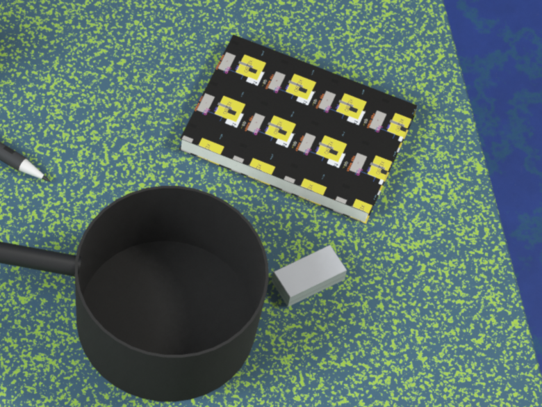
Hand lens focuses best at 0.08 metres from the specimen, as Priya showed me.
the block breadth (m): 0.04
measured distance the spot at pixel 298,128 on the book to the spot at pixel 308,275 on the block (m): 0.19
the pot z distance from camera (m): 2.29
